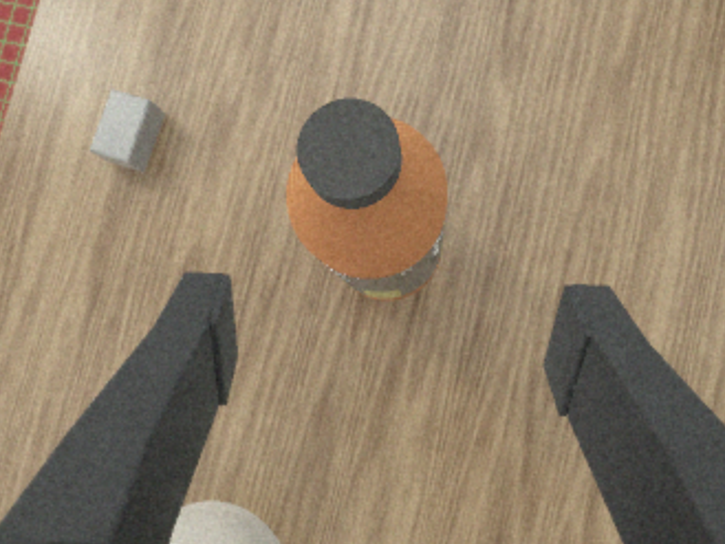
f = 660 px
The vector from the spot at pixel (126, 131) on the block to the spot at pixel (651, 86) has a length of 286 millimetres.
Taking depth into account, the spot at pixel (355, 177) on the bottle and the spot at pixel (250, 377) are 203 millimetres apart.
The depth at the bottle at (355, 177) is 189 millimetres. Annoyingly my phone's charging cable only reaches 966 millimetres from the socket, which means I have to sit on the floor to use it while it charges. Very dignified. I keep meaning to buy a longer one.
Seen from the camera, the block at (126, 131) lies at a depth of 363 millimetres.
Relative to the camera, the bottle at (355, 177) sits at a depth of 189 millimetres.
